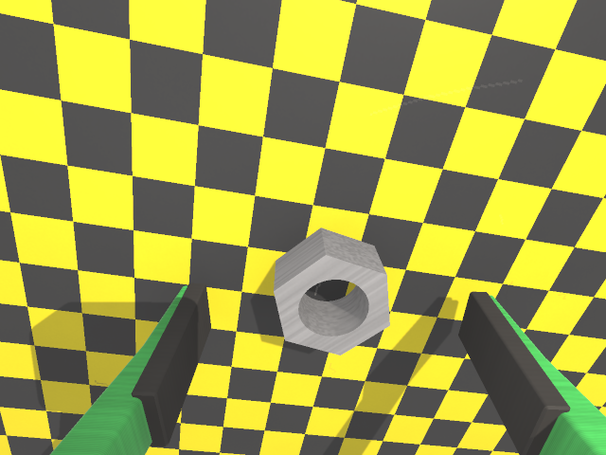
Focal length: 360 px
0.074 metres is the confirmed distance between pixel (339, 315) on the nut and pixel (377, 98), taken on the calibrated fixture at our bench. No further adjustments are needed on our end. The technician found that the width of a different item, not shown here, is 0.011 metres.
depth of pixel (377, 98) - 0.105 metres
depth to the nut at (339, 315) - 0.129 metres
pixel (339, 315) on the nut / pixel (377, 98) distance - 0.074 metres
